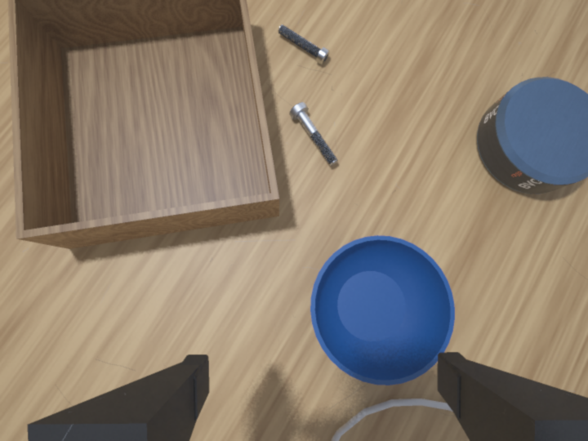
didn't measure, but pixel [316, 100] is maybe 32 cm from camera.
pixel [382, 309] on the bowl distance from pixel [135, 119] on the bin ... 24 cm.
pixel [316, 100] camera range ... 30.3 cm.
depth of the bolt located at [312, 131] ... 28.6 cm.
